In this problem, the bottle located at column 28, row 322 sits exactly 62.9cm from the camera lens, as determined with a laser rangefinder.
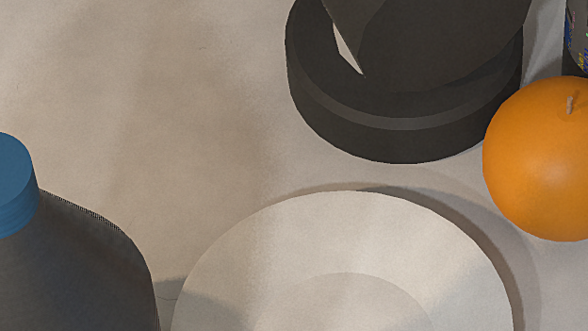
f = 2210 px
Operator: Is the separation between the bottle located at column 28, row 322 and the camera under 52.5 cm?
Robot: No.
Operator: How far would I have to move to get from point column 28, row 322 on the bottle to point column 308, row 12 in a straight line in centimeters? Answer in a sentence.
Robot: It comes to 35.8 cm.
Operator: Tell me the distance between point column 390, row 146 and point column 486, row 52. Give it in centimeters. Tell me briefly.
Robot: 5.9 cm
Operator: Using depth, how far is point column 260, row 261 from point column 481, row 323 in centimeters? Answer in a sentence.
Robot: I get 9.5 cm.
